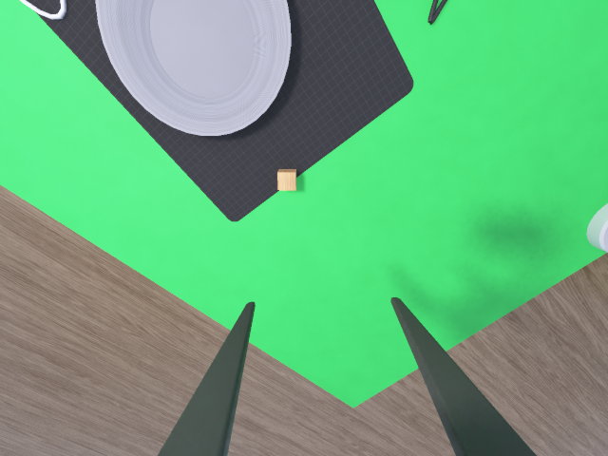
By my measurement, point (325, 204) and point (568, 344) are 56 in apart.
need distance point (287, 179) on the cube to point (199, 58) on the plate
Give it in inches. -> ~5 in.
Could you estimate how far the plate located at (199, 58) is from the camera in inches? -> ~8.5 in.
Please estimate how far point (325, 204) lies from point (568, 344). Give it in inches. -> 56 in.
